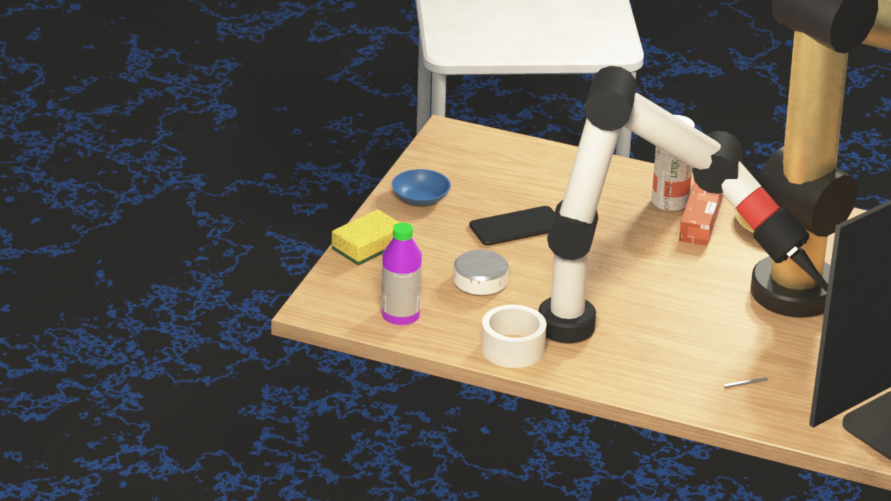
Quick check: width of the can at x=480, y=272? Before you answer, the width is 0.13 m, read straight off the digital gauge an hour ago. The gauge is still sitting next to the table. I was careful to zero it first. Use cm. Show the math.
Actual span = 13.0 cm (given)
Answer: 13.0 cm
